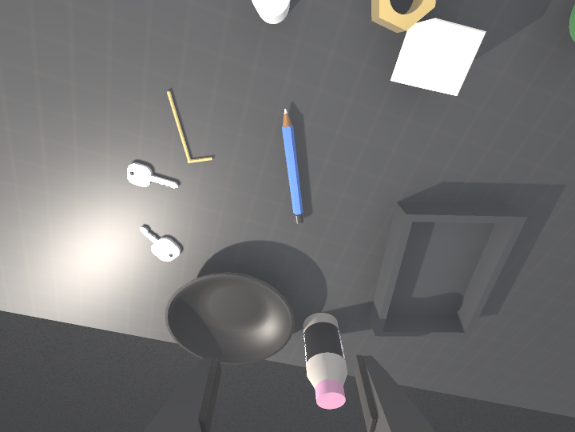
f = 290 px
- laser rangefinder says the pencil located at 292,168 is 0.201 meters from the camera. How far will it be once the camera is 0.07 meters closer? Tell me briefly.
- That would be 0.131 meters.
